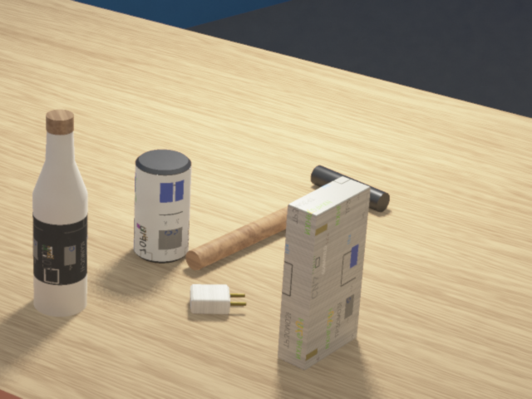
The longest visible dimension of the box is 0.2 metres.
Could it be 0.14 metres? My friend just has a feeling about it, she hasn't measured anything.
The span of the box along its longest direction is 0.2 metres.
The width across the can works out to 0.06 metres.
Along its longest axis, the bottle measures 0.24 metres.
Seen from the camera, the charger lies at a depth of 1.82 metres.
